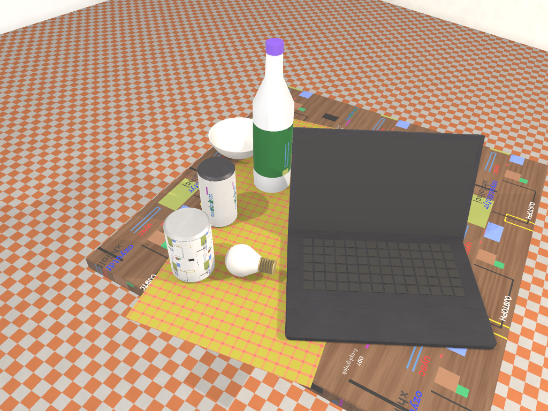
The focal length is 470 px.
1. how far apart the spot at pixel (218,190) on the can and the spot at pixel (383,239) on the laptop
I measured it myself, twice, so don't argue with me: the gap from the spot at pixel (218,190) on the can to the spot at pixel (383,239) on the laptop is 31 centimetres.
Straight line: 31 centimetres.
